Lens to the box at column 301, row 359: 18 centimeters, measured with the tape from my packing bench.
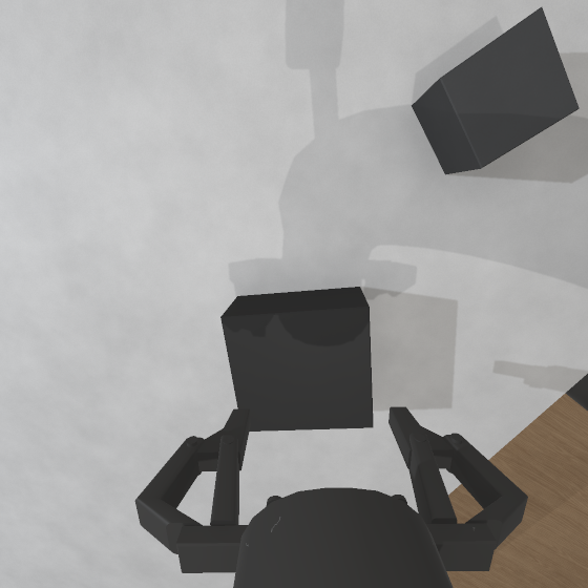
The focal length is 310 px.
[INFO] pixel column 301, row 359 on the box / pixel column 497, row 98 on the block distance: 15.5 centimeters
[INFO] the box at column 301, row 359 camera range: 18 centimeters
